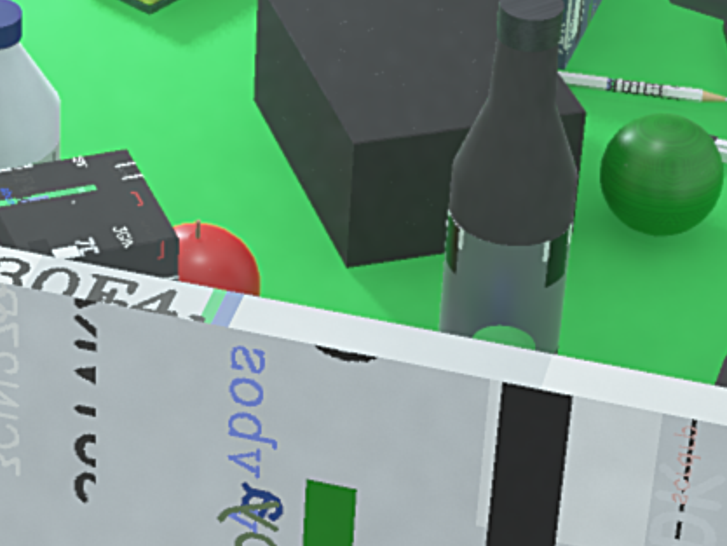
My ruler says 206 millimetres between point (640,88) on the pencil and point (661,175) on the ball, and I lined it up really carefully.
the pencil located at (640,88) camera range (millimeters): 2239
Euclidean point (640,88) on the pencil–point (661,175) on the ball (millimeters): 206
